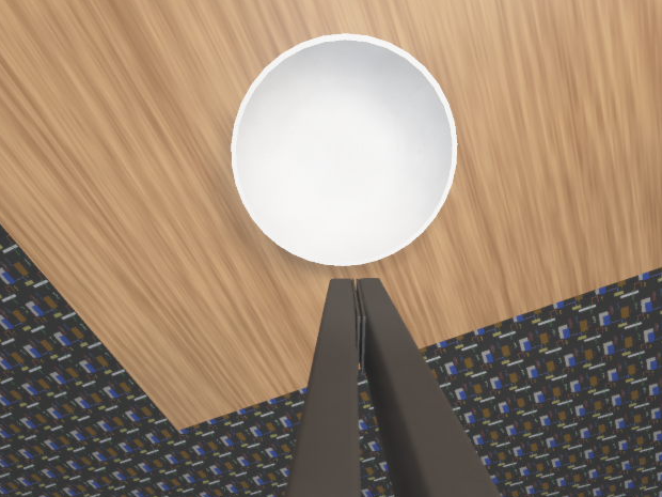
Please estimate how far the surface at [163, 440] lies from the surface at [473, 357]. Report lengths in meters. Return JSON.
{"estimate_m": 1.595}
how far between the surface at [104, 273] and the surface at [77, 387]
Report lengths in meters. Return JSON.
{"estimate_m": 1.75}
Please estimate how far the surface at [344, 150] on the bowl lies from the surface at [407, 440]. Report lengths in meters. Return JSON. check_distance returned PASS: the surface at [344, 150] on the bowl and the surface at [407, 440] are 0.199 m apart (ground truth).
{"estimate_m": 0.199}
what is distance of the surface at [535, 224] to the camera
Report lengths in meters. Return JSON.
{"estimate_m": 0.257}
